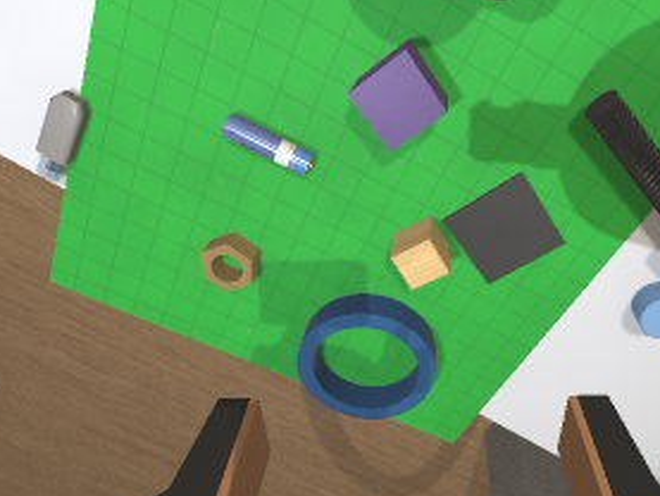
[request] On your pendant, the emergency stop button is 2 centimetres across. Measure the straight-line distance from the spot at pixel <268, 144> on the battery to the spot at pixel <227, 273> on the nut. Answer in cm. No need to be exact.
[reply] Estimated: 10 centimetres.
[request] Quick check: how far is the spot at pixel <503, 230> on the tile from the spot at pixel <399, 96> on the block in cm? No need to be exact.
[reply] I get 11 centimetres.
